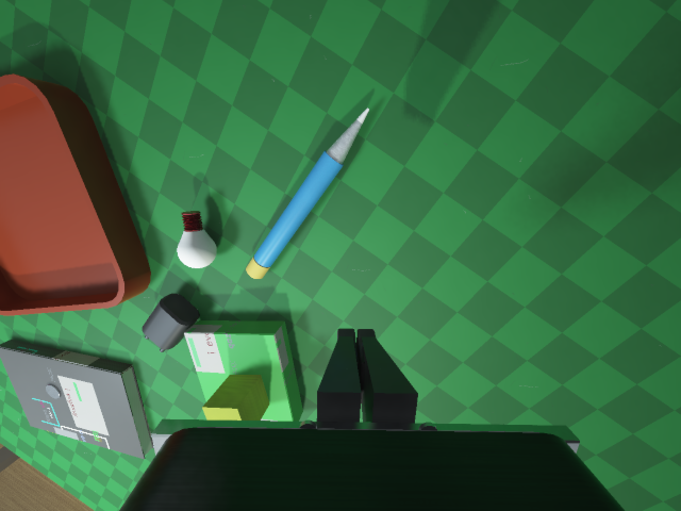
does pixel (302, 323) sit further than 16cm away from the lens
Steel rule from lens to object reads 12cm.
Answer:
no
